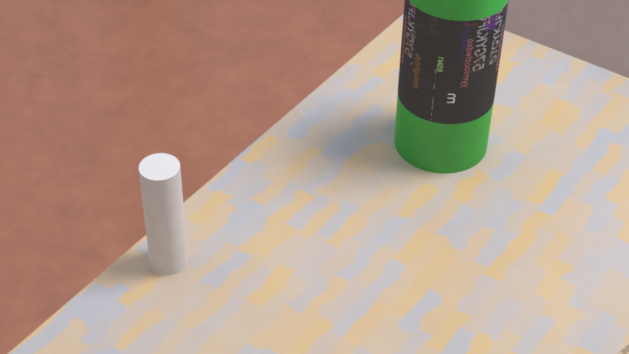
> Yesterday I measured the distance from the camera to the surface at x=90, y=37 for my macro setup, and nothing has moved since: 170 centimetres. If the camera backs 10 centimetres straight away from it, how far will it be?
180 centimetres
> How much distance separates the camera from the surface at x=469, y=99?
about 51.1 centimetres
